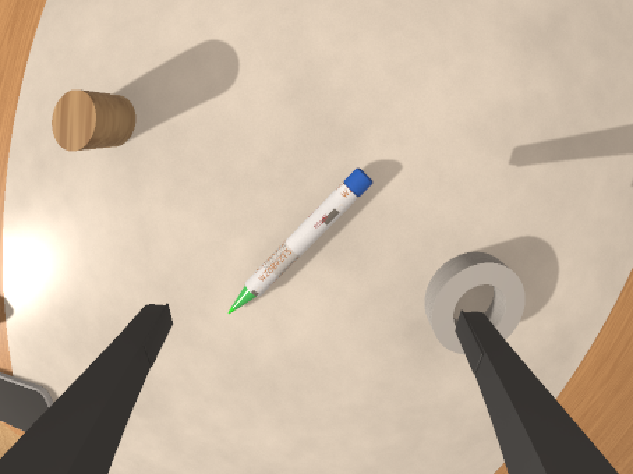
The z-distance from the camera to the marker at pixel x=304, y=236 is 0.184 m.
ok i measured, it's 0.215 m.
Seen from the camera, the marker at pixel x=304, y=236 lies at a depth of 0.215 m.
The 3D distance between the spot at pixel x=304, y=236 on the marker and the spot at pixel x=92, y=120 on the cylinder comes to 0.142 m.
